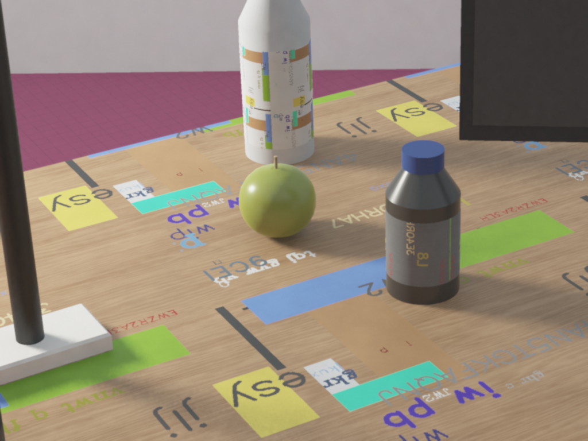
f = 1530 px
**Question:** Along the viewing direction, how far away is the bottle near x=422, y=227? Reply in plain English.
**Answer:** Measured from the camera, the bottle near x=422, y=227 is 107 cm away.

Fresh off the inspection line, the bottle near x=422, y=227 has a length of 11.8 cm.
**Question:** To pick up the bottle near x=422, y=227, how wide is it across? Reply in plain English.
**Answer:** The bottle near x=422, y=227 has a width of 5.3 cm.

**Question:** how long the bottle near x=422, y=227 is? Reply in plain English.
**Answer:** The overall length of the bottle near x=422, y=227 works out to 11.8 cm.

